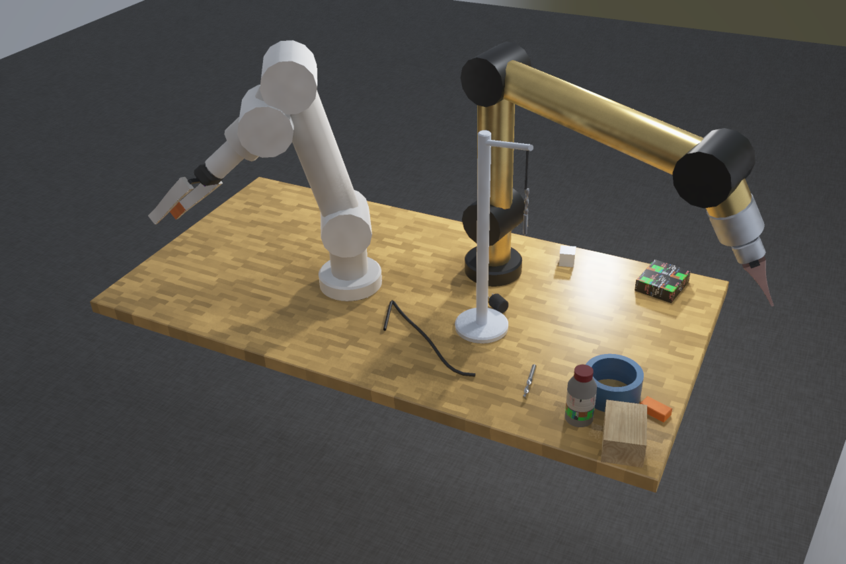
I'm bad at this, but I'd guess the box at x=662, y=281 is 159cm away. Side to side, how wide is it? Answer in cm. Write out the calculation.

Depth ≈ 172.3 cm
Edge pixels: (642, 274), (682, 287)
Size in pixels = √((682 − 642)² + (287 − 274)²) = 42 px
Focal length ≈ 870 px
Physical size = depth × size in pixels ÷ focal length = 172.3 × 42 ÷ 870 = 8.3 cm
